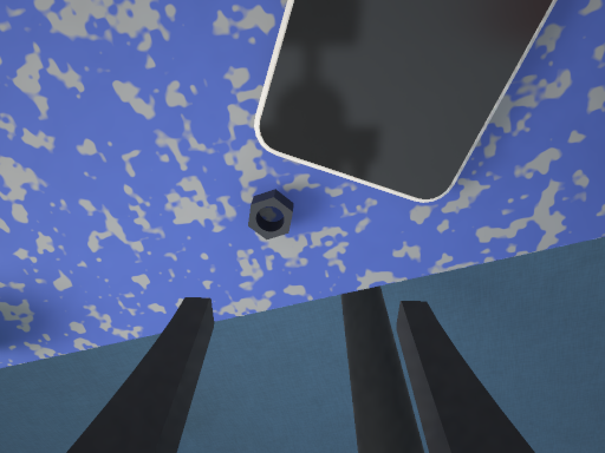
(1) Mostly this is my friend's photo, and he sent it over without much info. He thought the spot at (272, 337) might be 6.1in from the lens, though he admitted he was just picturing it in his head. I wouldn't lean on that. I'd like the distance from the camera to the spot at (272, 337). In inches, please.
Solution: About 51.2in.
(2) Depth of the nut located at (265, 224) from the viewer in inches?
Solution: Around 6.1in.
